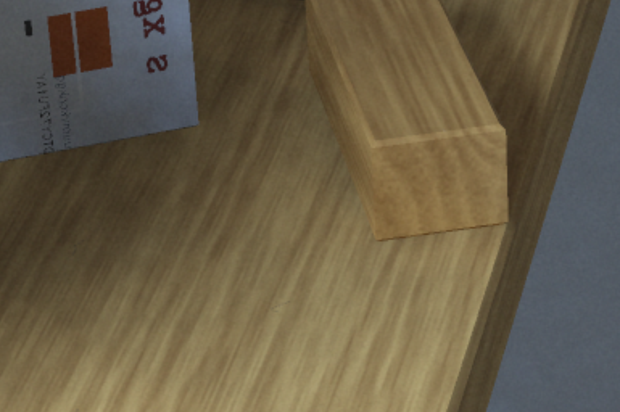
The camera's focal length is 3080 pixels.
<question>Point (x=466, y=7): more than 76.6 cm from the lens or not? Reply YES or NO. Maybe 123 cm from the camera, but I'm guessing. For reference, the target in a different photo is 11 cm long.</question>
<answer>YES</answer>
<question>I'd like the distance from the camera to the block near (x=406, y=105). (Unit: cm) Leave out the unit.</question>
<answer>79.6</answer>
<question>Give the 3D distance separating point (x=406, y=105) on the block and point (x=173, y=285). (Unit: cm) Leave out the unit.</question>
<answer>7.7</answer>
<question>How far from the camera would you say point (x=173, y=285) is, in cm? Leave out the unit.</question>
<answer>78.2</answer>
